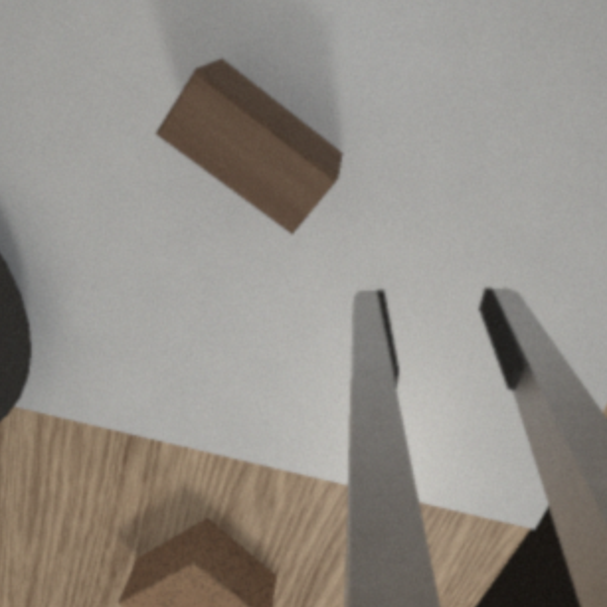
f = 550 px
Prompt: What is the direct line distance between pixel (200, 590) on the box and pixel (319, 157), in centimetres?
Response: 24.7cm.

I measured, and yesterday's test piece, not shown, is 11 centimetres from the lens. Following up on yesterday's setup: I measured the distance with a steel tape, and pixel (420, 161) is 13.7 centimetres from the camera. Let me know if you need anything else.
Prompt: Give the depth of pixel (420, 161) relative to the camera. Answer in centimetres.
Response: 13.7cm.

